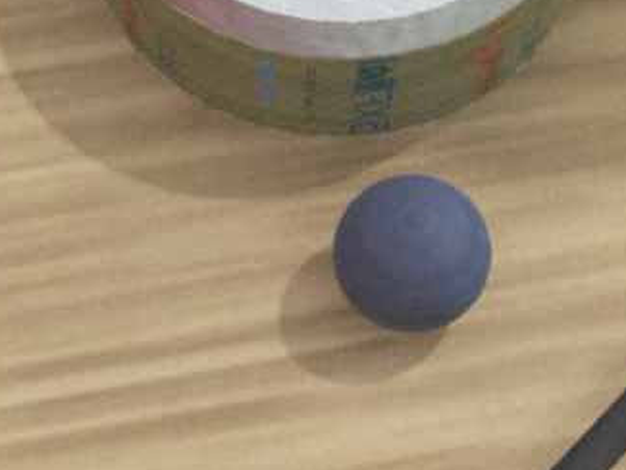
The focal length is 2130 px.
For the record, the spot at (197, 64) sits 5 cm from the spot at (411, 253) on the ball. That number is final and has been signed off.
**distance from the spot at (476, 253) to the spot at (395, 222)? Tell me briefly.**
Straight line: 1.4 cm.

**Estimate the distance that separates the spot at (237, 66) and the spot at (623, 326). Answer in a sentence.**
It comes to 7.5 cm.

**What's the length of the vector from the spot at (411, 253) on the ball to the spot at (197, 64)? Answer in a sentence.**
You said it's 5 cm.

